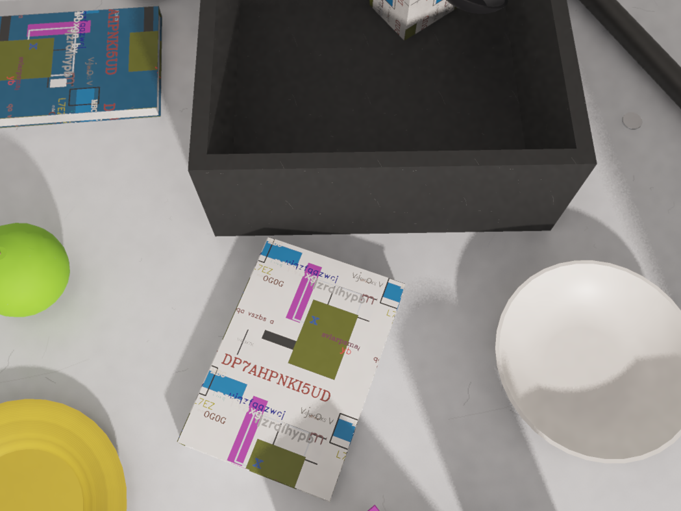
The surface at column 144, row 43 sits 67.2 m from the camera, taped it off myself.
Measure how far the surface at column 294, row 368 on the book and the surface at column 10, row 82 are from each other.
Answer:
39.3 centimetres
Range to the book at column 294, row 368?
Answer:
54.3 centimetres
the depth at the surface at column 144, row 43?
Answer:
That 67.2 m doesn't fit this picture. I'd estimate 67.2 centimetres.
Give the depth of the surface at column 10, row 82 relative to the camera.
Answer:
65.4 centimetres
